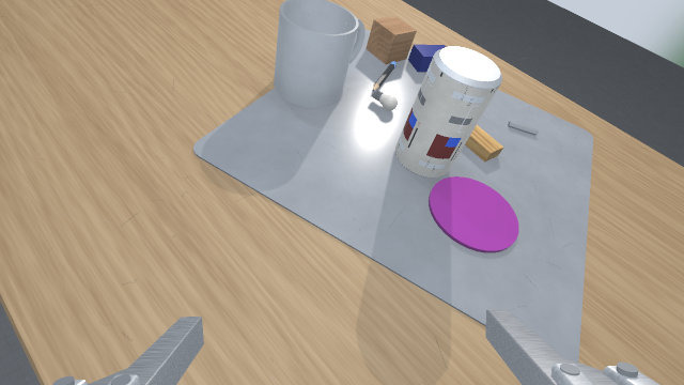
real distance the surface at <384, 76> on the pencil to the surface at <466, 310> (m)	0.333
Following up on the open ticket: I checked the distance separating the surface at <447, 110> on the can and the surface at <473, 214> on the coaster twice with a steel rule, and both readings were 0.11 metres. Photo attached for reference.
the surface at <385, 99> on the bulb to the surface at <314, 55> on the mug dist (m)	0.11
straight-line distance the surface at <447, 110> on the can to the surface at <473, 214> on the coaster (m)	0.11
